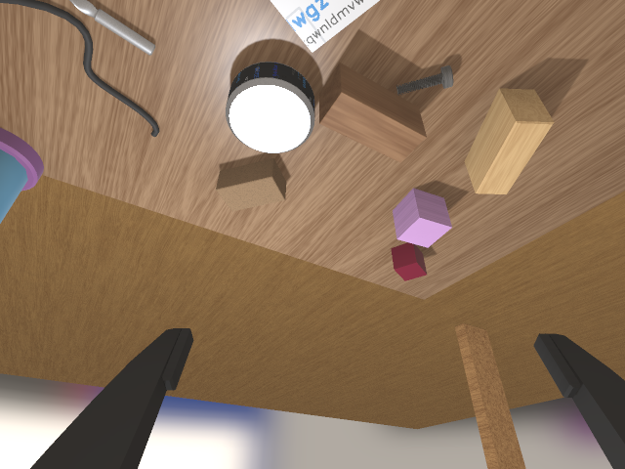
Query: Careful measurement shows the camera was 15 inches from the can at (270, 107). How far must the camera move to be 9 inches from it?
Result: 6 inches
